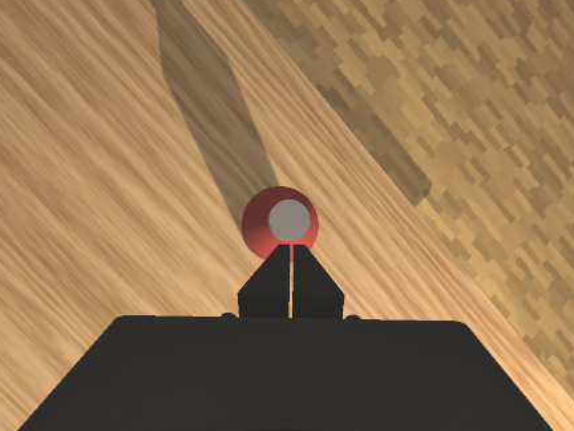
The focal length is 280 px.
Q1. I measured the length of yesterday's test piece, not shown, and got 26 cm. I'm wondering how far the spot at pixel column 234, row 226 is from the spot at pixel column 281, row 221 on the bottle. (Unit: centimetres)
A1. 16.3 cm.

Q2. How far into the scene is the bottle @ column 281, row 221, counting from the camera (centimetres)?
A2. 20.3 cm.

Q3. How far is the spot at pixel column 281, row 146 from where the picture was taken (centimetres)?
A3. 37.4 cm.

